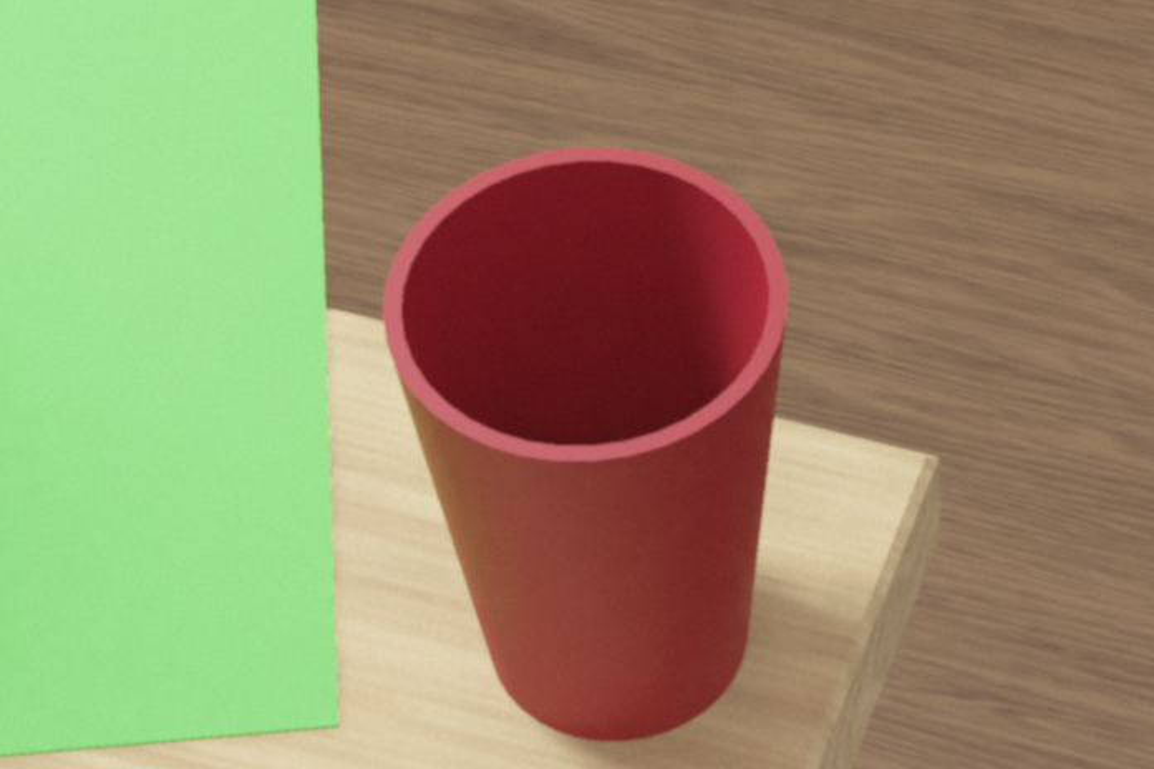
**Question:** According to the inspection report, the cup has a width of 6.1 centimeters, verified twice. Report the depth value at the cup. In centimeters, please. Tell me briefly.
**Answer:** The distance from the camera to the cup is 85.2 centimeters.

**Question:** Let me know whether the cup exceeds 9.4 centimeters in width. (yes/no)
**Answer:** no

